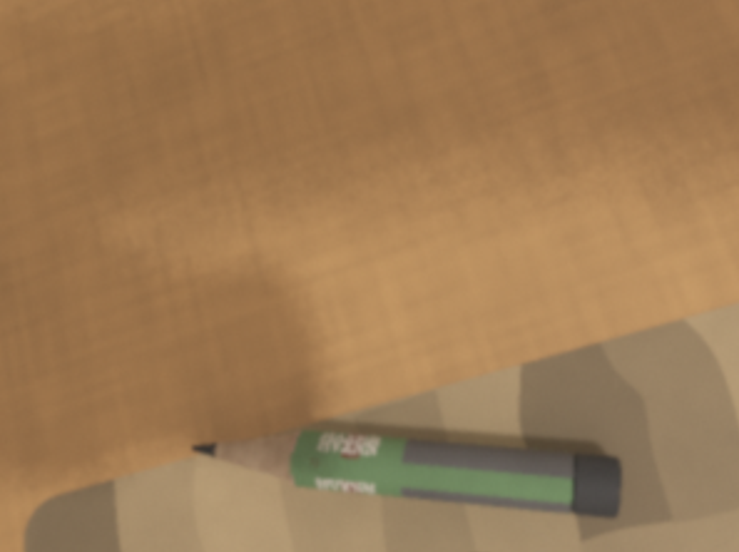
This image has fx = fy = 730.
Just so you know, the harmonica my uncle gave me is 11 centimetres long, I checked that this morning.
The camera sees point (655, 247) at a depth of 23.9 centimetres.
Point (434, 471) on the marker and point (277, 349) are 7.6 centimetres apart.
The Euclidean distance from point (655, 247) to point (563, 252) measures 3 centimetres.
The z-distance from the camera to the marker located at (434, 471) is 21.7 centimetres.
